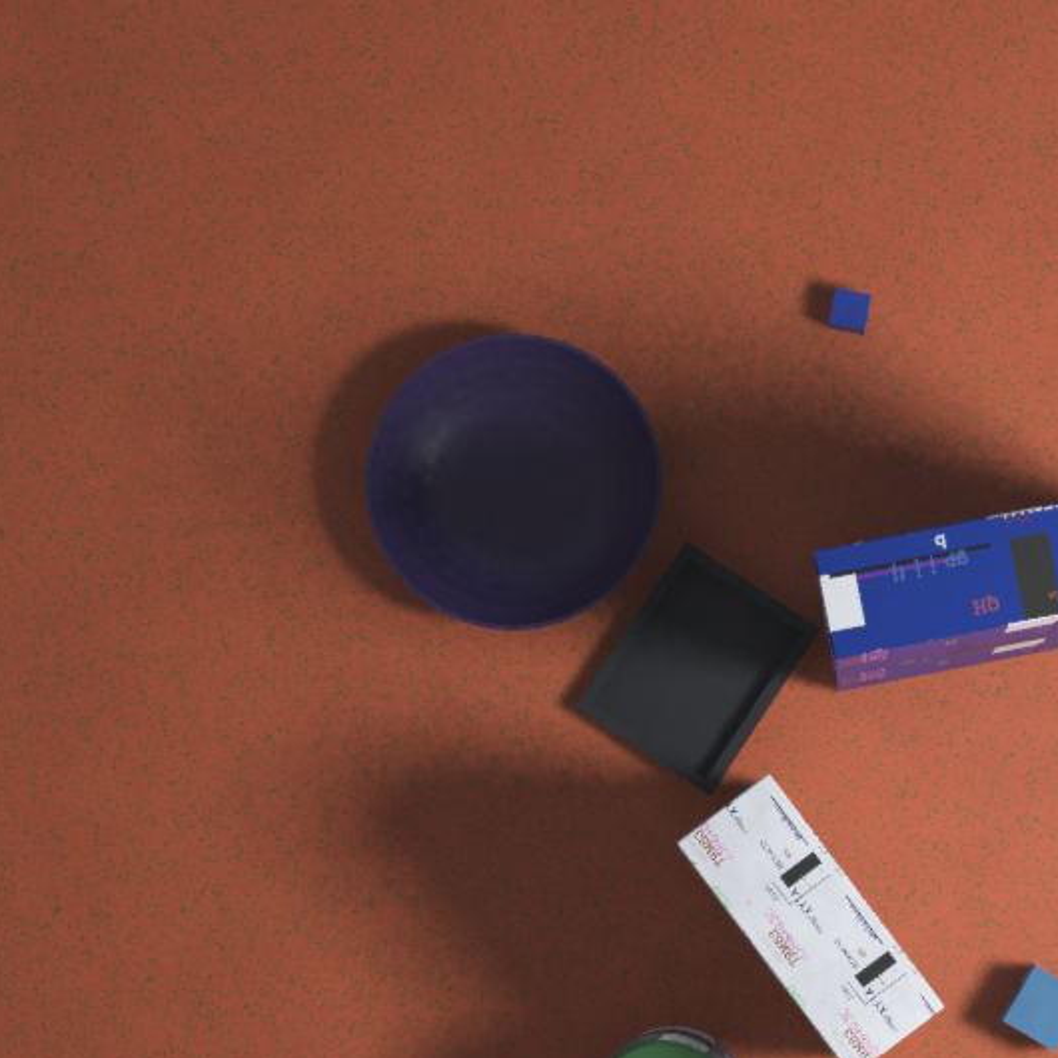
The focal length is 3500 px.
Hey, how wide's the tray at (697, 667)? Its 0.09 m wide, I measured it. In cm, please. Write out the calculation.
Actual size = 9.0 cm, as given
Answer: 9.0 cm
